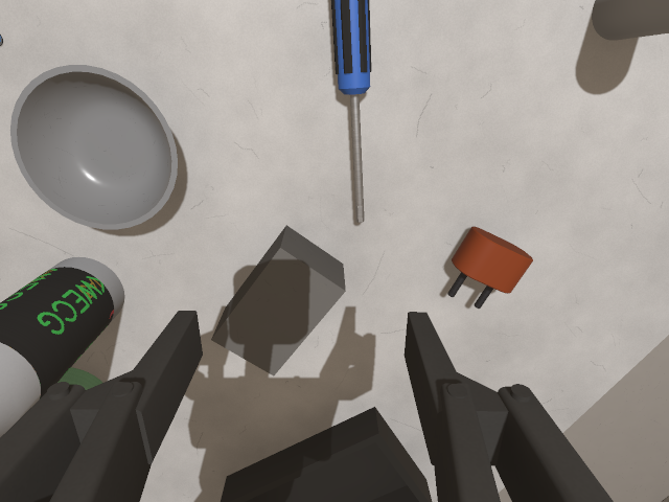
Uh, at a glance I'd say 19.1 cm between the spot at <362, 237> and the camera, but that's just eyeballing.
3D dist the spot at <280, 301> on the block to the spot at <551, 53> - 19.4 cm
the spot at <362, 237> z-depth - 25.8 cm
